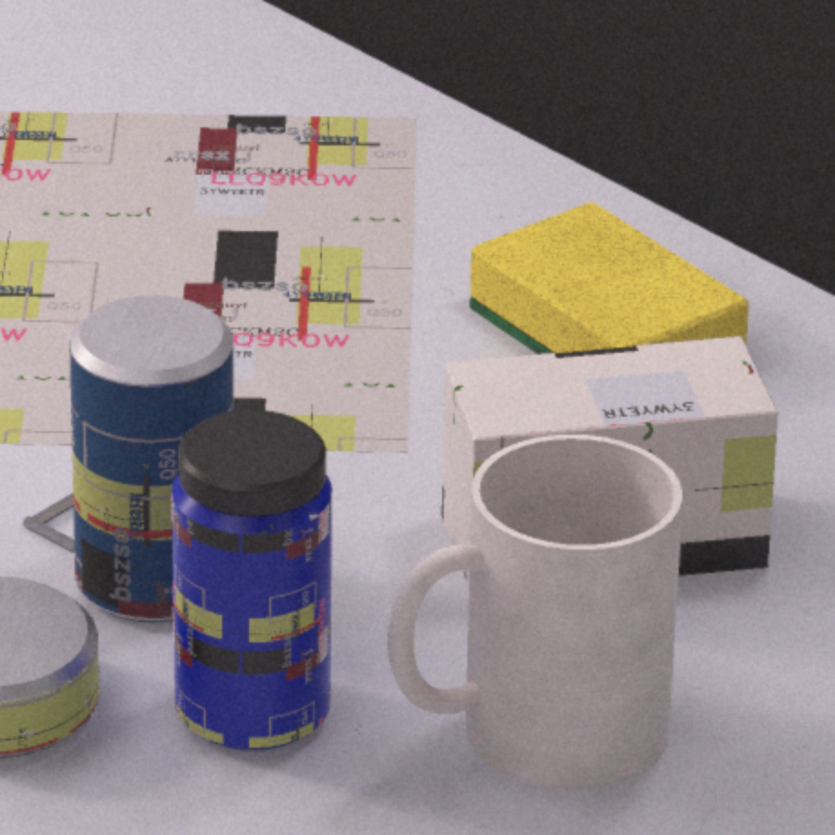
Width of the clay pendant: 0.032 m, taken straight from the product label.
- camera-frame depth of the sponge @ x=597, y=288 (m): 2.19
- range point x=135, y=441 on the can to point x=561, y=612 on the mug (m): 0.2
